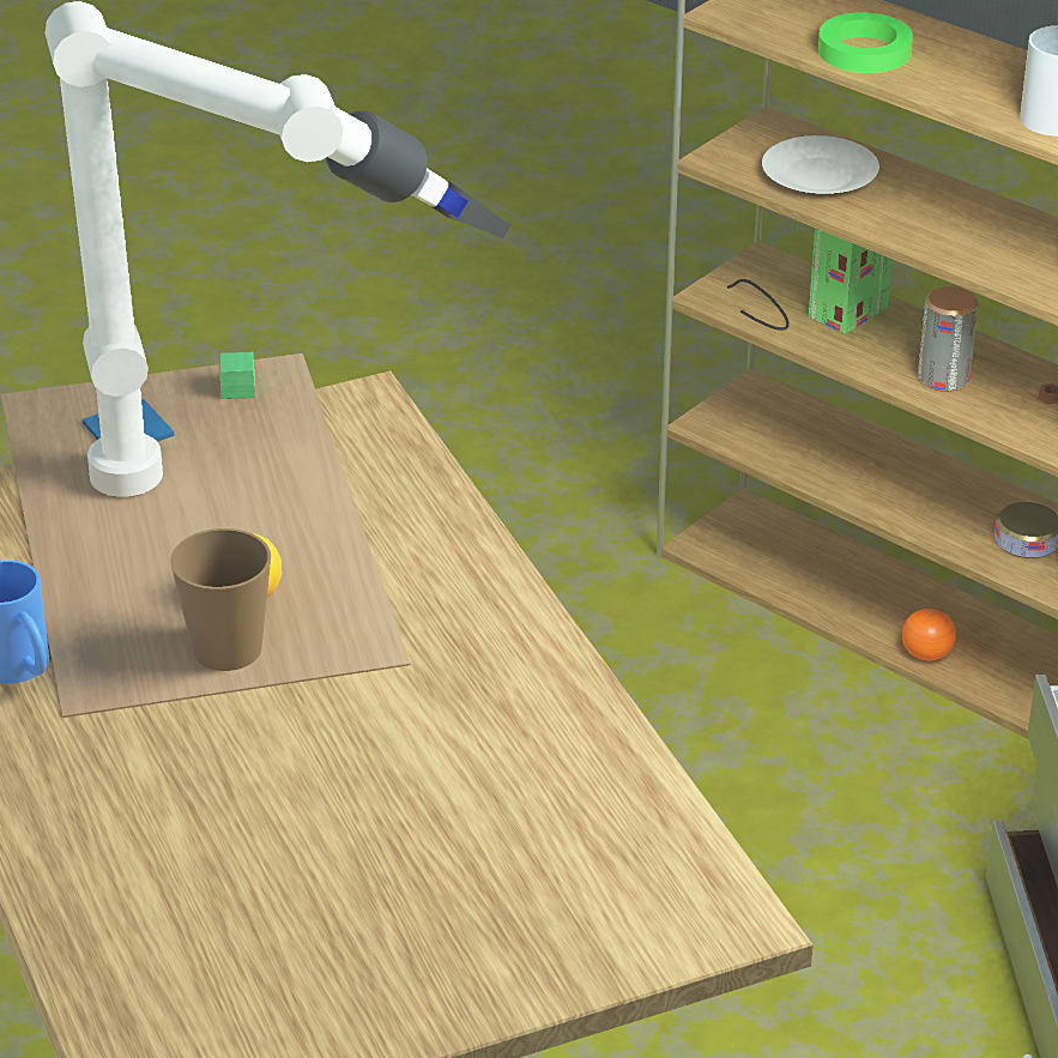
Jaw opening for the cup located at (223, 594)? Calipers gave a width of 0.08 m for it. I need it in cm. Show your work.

Physical size ≈ 8.0 cm, as given
So the width is 8.0 cm.
